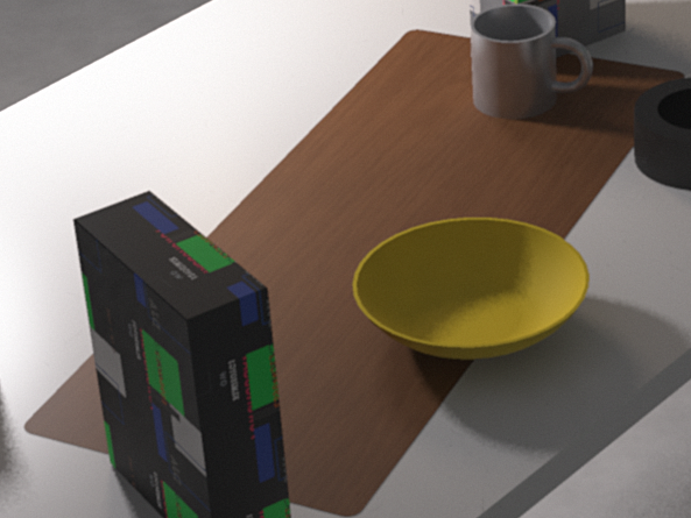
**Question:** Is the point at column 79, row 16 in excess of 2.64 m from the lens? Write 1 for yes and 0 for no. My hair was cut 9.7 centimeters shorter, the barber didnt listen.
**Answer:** 1

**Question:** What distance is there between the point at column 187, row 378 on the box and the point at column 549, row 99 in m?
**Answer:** roughly 0.7 m

